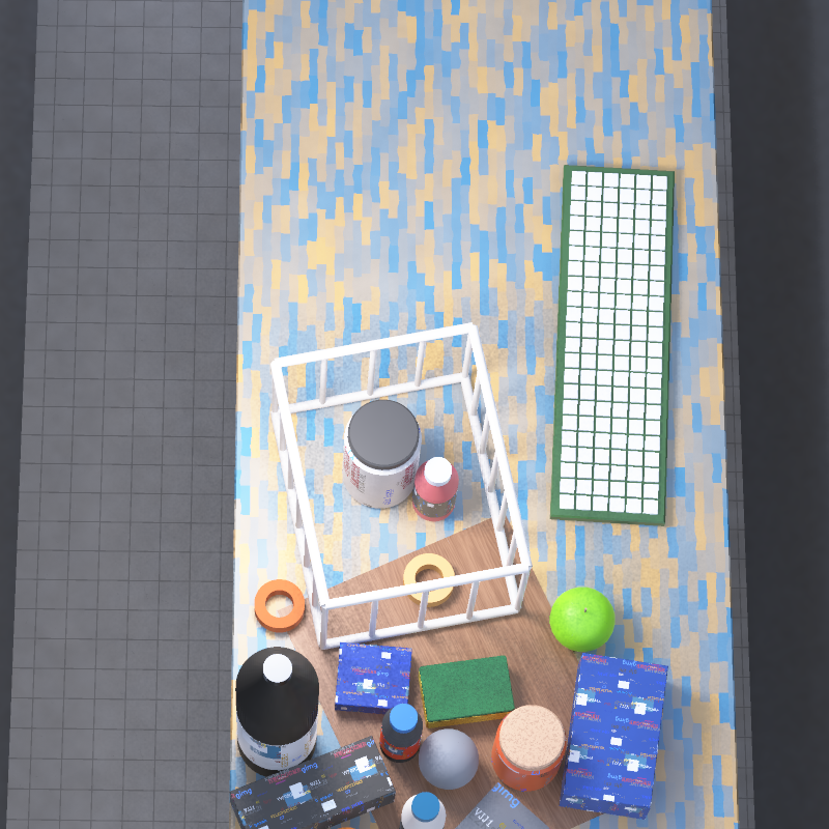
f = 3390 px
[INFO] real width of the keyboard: 13 cm
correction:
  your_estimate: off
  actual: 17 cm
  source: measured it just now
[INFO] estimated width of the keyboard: 17 cm
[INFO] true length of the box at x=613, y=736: 22 cm
